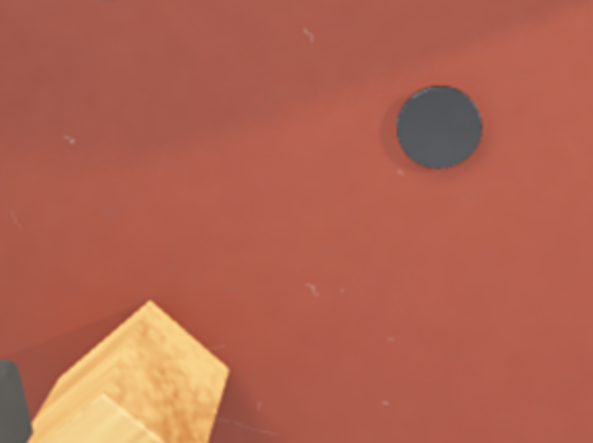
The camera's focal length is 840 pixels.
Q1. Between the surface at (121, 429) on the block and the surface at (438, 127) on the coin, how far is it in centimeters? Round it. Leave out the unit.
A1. 9

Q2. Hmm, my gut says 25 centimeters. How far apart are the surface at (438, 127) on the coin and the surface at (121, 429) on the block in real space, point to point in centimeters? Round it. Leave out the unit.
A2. 9

